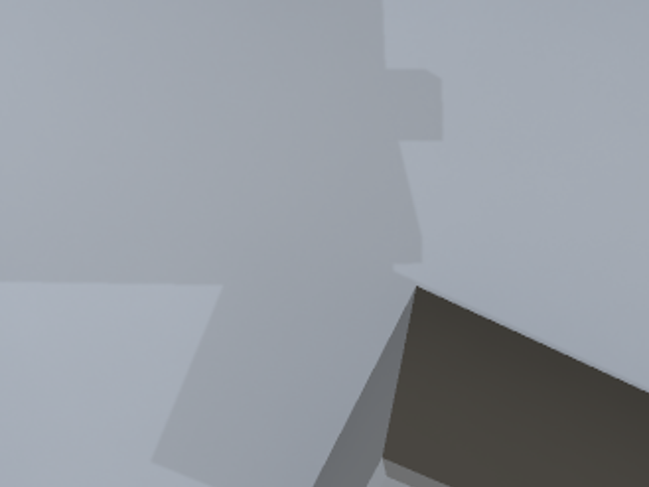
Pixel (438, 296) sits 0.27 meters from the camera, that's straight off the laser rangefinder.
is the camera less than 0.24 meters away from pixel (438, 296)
no
